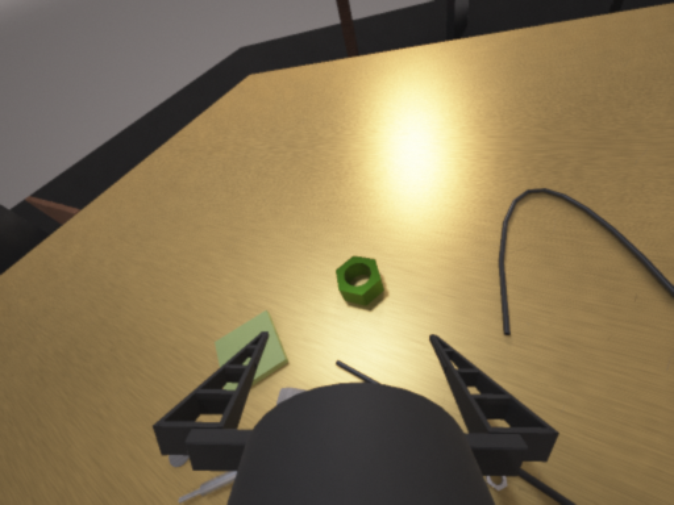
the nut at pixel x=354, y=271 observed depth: 10 inches
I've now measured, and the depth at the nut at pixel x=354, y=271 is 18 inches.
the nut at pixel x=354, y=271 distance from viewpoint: 18 inches
